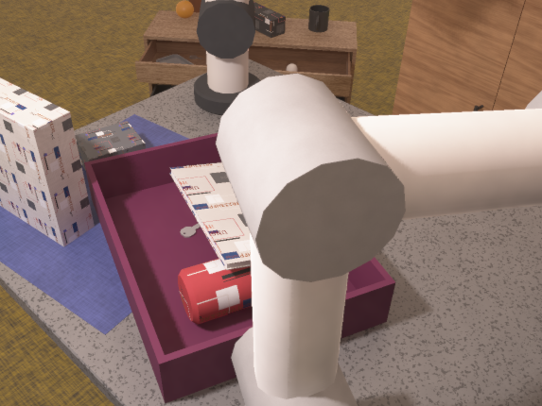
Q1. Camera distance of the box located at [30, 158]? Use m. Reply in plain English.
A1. I'd say 0.788 m.

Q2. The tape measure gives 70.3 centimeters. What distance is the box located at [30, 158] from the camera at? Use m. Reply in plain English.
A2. The depth is 0.703 m.

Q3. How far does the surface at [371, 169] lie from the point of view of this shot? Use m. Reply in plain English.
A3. 0.303 m from the camera.

